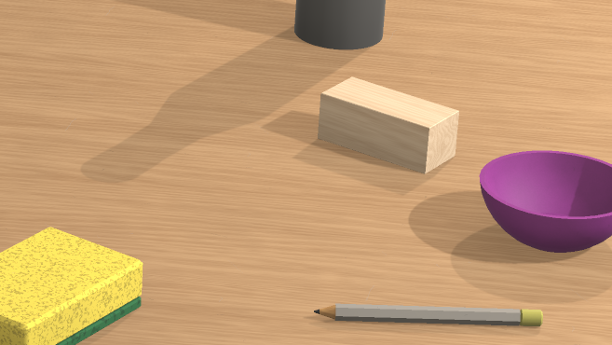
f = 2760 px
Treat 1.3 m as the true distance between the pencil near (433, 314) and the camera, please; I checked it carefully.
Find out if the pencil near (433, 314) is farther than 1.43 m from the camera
No
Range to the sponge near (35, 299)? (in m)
1.25 m
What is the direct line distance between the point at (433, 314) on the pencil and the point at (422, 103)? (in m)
0.2 m
